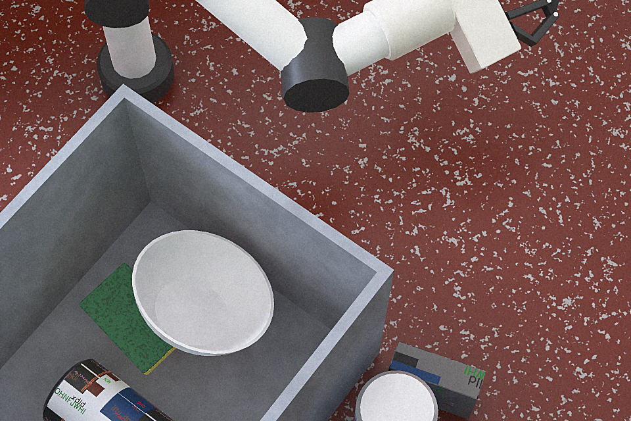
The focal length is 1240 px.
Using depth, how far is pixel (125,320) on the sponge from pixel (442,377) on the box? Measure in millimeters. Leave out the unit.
300
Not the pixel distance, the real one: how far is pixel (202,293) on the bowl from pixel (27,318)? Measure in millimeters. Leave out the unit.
179
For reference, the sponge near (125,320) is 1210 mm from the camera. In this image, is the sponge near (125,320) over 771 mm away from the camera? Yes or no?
Yes
